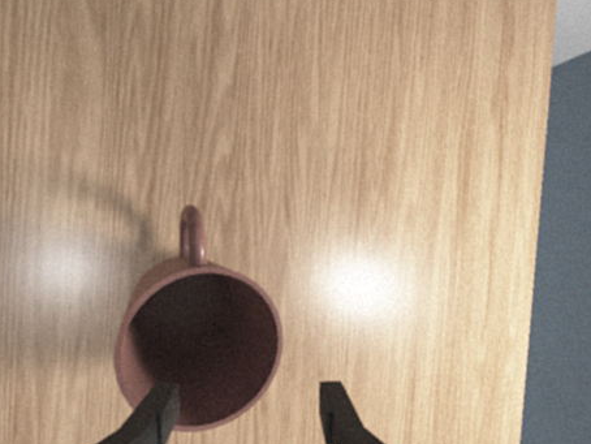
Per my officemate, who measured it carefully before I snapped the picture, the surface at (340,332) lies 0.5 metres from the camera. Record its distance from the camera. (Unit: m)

0.5 metres

